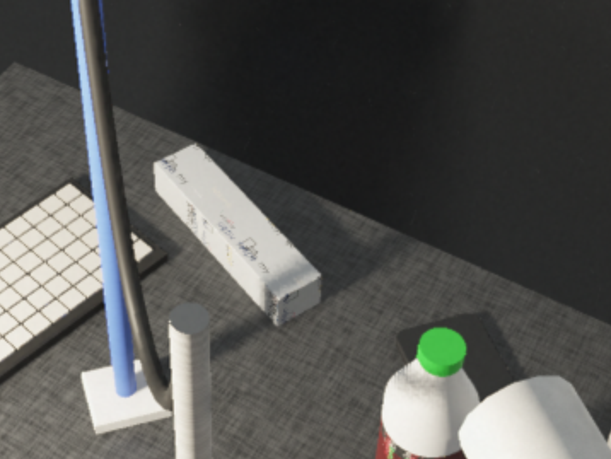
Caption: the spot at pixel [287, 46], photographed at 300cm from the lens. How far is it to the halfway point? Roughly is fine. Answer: 150cm
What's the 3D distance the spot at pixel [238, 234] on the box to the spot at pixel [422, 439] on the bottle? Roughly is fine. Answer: 41cm
